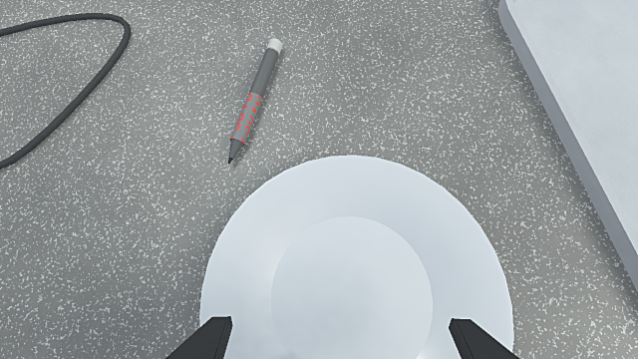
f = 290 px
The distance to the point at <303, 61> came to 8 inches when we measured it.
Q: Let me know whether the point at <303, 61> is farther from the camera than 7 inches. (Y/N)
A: Y
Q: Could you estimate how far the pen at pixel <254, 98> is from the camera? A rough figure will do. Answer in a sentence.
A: The z-distance from the camera to the pen at pixel <254, 98> is 7 inches.
